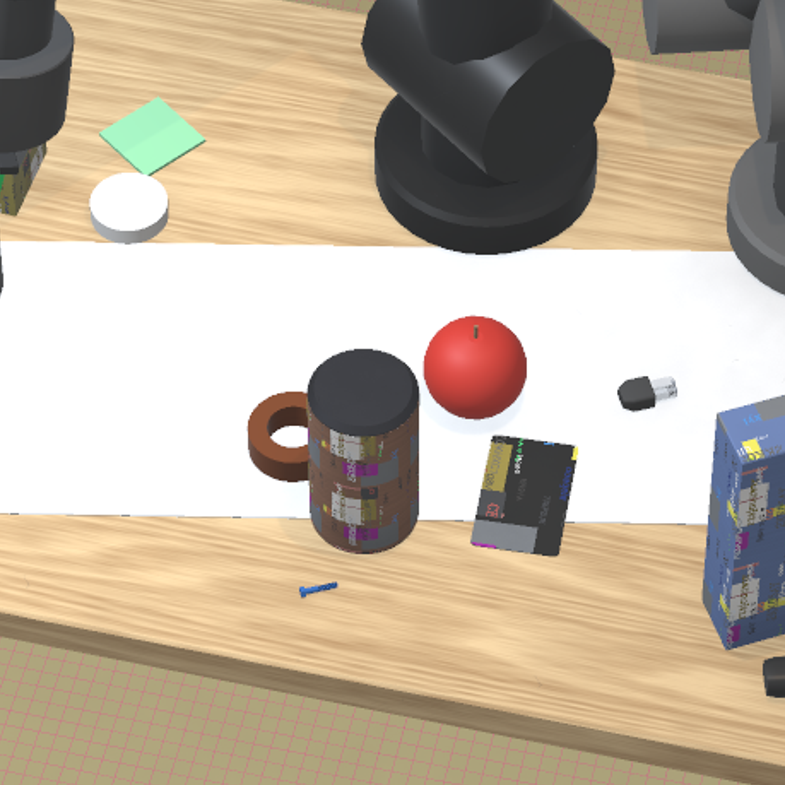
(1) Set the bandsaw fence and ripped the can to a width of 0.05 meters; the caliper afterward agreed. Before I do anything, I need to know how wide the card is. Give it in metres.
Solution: 0.04
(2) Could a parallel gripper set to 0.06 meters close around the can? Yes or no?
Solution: Yes.
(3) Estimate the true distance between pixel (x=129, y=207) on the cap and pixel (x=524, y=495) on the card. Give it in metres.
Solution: 0.26
